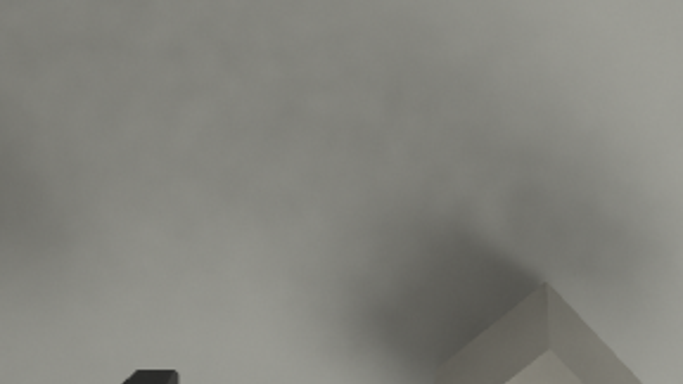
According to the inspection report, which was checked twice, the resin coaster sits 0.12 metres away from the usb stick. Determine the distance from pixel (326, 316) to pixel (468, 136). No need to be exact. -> 0.03 metres.
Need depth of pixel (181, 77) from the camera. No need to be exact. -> 0.16 metres.
